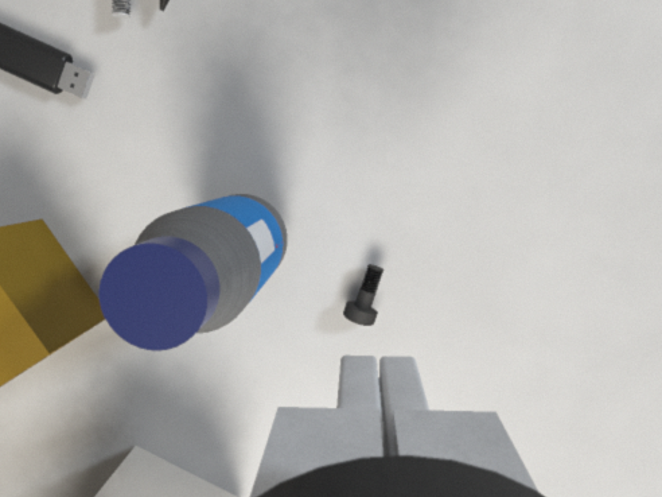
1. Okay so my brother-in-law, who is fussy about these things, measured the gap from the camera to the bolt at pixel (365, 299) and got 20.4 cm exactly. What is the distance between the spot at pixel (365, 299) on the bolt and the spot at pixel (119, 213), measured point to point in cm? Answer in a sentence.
From the spot at pixel (365, 299) on the bolt to the spot at pixel (119, 213) it is 10 cm.
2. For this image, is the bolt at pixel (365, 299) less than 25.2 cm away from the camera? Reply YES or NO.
YES
